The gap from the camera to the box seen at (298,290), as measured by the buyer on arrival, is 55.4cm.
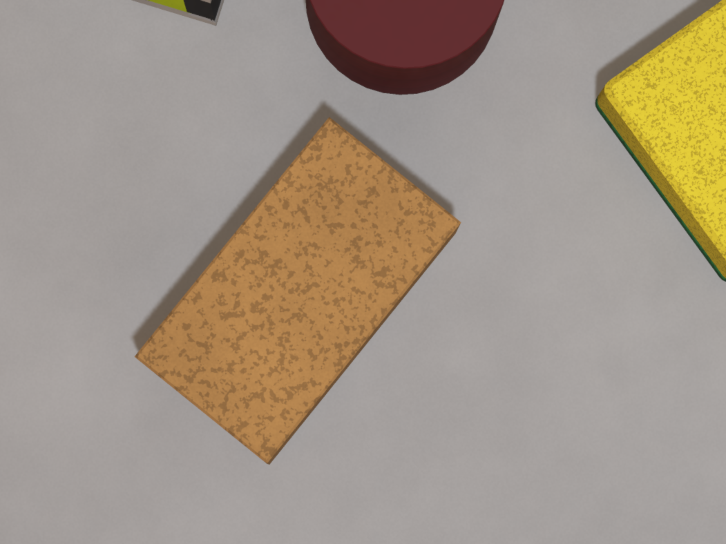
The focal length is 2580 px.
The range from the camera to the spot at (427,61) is 54.7cm.
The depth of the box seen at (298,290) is 55.4cm.
